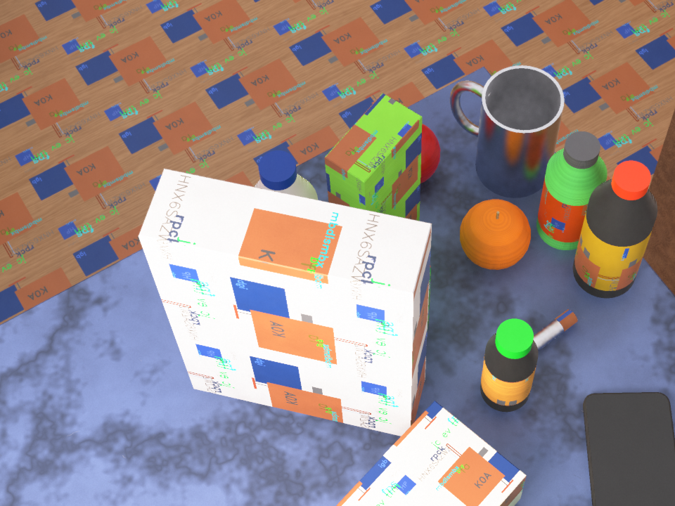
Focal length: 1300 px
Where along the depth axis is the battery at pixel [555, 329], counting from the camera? 115.7 centimetres
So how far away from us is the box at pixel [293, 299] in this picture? 94 centimetres
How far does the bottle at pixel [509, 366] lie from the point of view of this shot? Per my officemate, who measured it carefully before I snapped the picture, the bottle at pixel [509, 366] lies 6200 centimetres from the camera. That 6200 centimetres doesn't fit this picture. I'd estimate 106.1 centimetres.
